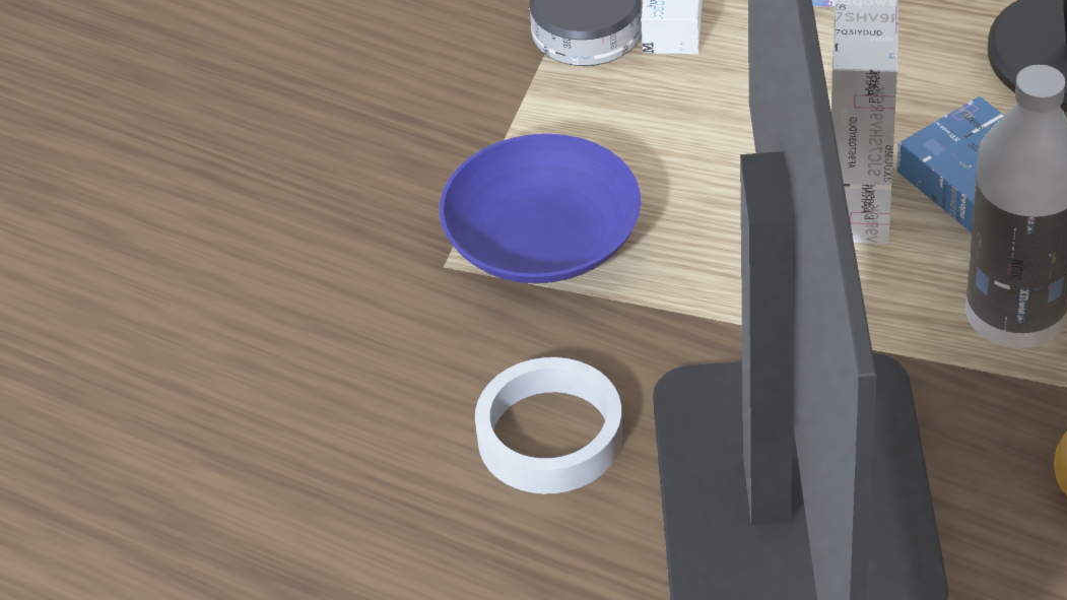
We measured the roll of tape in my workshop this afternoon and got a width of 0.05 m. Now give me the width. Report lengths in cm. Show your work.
Physical size = 5.0 cm, as given
So the width is 5.0 cm.
